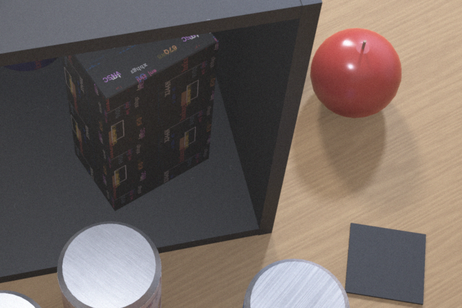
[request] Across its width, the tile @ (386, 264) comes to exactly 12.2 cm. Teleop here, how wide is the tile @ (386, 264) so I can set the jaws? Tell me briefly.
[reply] Edge to edge, the tile @ (386, 264) spans 12.2 cm.
